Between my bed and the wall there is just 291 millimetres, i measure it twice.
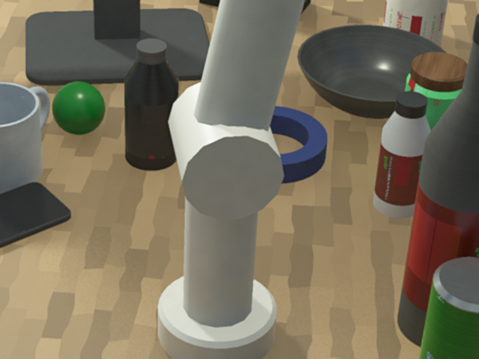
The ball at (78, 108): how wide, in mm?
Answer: I'd put it at 55 millimetres.
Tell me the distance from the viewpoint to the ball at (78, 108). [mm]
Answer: About 1257 millimetres from the camera.
